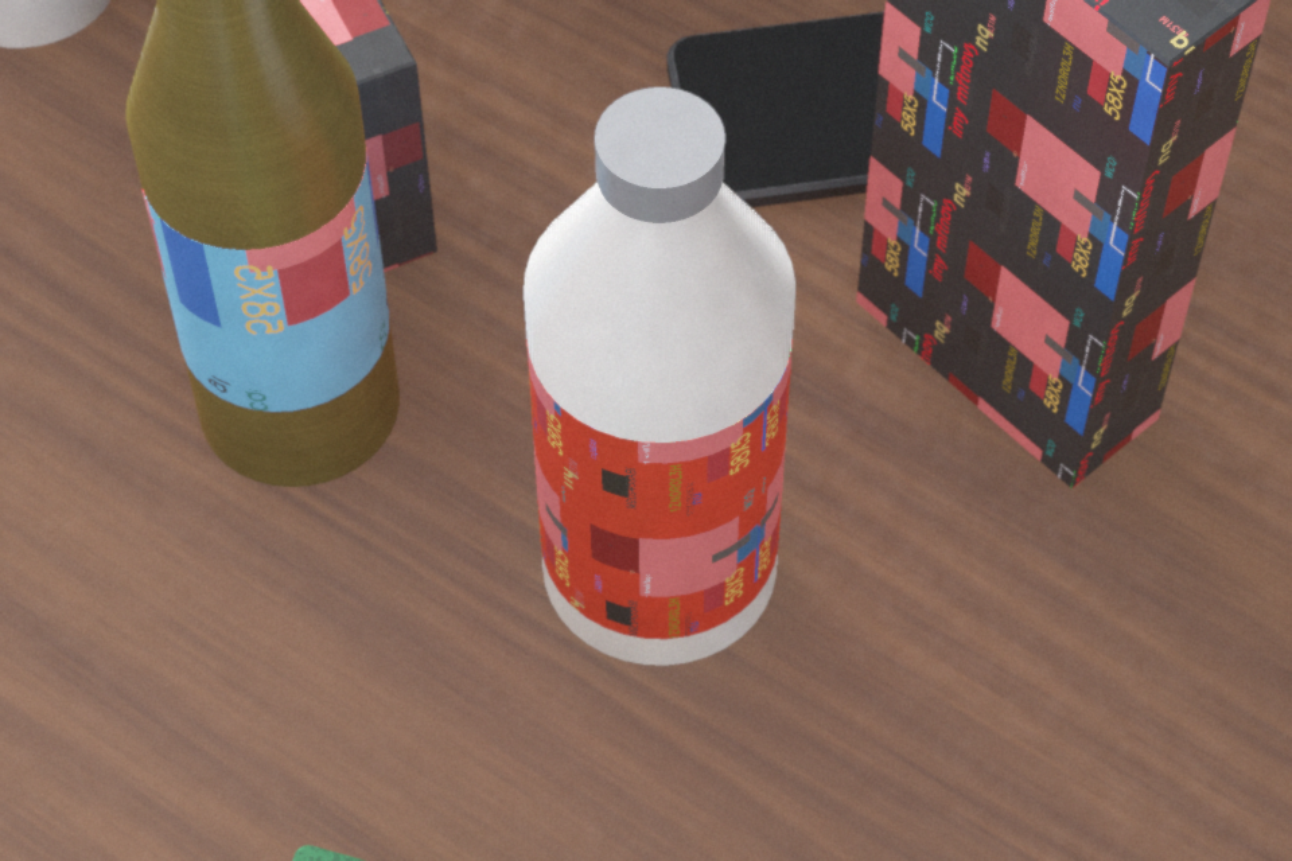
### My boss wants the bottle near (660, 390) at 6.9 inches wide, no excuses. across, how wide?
2.6 inches

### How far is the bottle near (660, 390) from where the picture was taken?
26.6 inches

